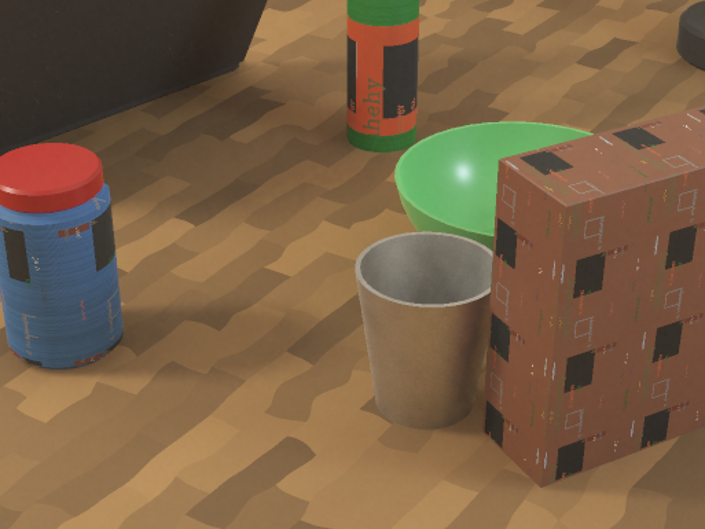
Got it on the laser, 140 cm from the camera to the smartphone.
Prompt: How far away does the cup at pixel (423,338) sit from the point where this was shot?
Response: I'd say 80.9 cm.

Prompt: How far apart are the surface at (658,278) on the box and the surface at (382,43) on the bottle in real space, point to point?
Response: I get 41.9 cm.

